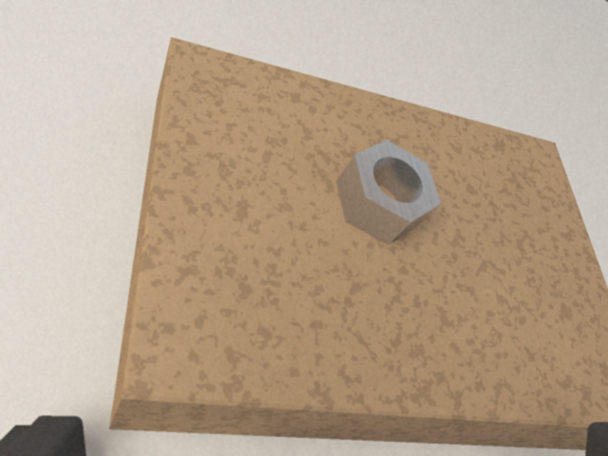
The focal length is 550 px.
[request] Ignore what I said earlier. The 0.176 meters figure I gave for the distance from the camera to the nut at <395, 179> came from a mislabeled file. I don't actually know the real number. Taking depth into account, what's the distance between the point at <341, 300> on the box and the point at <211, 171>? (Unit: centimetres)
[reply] The distance from the point at <341, 300> on the box to the point at <211, 171> is 5.1 centimetres.
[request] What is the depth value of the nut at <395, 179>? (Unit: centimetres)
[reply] The nut at <395, 179> is at a depth of 17.4 centimetres.
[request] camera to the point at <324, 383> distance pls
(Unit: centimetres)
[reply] The z-distance from the camera to the point at <324, 383> is 13.6 centimetres.
